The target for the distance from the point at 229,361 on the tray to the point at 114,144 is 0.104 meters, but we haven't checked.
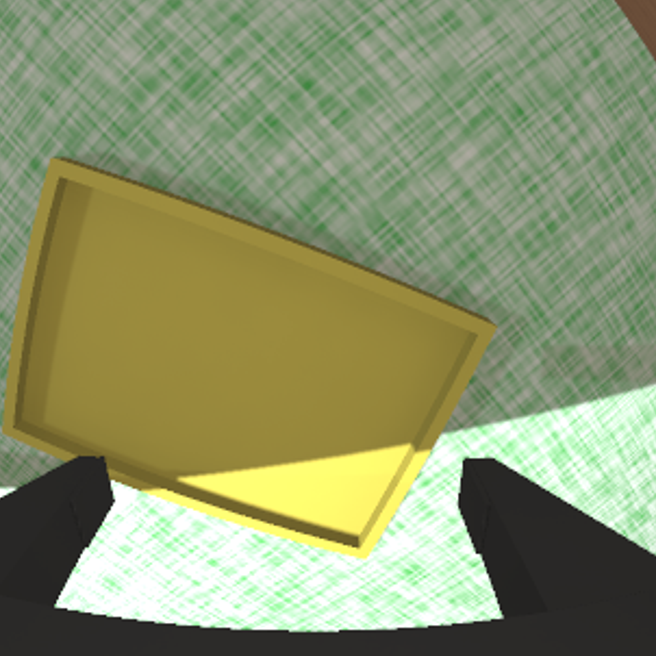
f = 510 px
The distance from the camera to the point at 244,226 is 0.161 meters.
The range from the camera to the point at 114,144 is 0.16 meters.
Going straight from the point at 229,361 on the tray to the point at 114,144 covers 0.09 meters.
